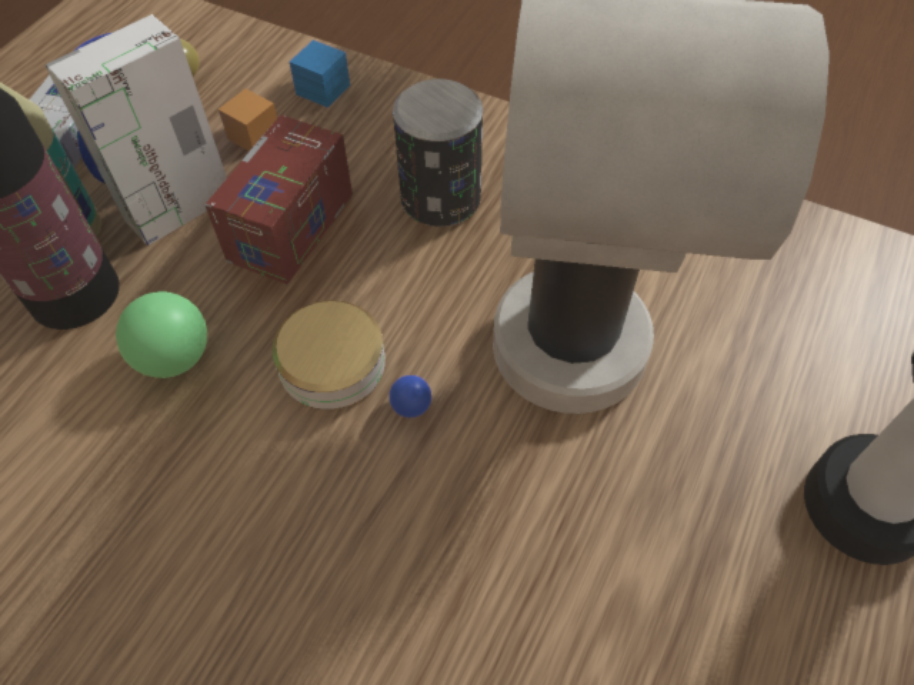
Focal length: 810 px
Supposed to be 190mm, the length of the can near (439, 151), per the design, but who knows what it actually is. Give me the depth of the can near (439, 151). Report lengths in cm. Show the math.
Real size ≈ 12.5 cm
Opposite edges: (437, 79), (437, 226)
Size in pixels = 226 - 79 = 147 px
Depth = focal length × real size / size in pixels = 810 × 12.5 / 147 = 68.9 cm
